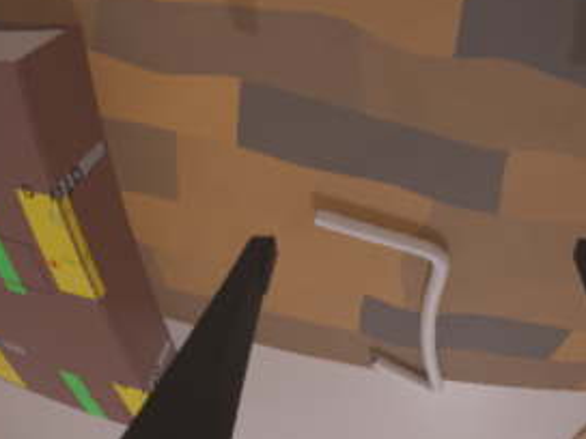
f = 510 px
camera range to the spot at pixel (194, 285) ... 21.8 cm
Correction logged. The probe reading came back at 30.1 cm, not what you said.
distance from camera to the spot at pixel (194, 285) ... 30.1 cm
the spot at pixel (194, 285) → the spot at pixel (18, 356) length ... 17.2 cm
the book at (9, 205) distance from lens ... 22.8 cm
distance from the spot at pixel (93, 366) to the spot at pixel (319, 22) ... 25.8 cm
